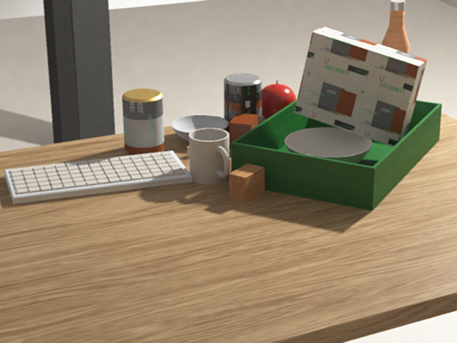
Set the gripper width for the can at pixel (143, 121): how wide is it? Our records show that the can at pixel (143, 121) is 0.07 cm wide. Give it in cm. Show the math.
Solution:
0.07 cm can't be right, so I'll go by the picture.
Distance from the camera ≈ 183.0 cm
Edges: (123, 122), (163, 120)
Span in the image = √((163 - 123)² + (122 - 120)²) = 40 px
Focal length ≈ 1000 px
Actual span = distance from the camera · span in the image / focal length = 183.0 · 40 / 1000 = 7.3 cm
